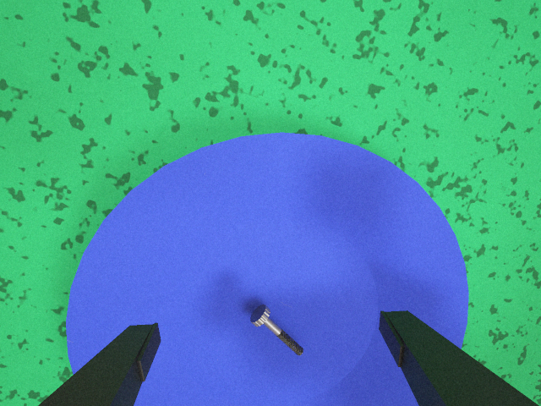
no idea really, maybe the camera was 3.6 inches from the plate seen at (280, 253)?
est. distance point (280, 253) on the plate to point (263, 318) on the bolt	1.7 inches
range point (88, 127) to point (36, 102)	1.1 inches
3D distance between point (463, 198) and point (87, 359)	10.5 inches
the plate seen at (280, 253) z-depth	8.1 inches
